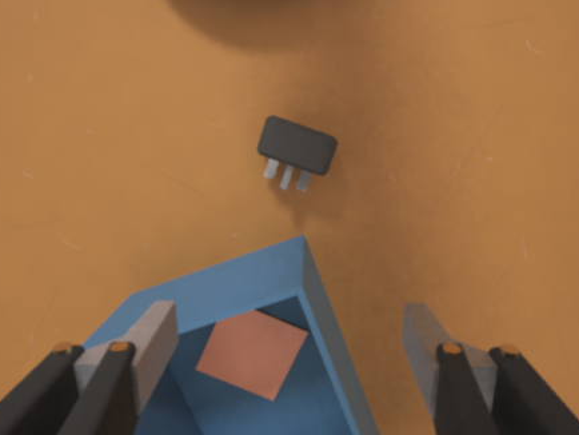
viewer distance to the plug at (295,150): 24.8 centimetres
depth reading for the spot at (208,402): 32.7 centimetres
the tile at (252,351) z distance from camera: 31.1 centimetres
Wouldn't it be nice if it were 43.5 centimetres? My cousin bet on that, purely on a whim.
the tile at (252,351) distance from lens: 31.1 centimetres
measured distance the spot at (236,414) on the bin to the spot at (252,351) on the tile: 5.8 centimetres
